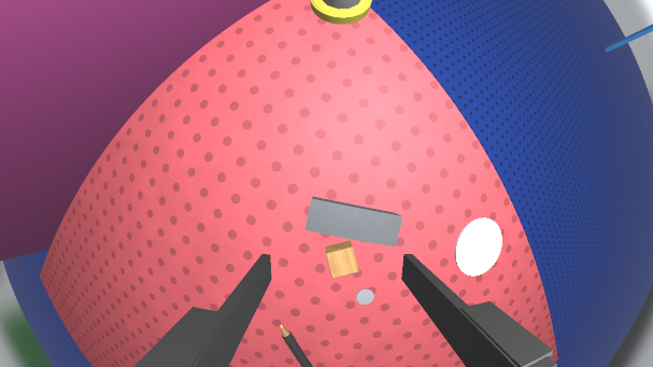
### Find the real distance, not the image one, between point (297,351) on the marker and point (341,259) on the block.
roughly 16.3 centimetres

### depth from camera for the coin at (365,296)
About 29.7 centimetres.

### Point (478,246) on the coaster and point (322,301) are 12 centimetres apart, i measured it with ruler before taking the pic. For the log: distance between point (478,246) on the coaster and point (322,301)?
It comes to 12 centimetres.

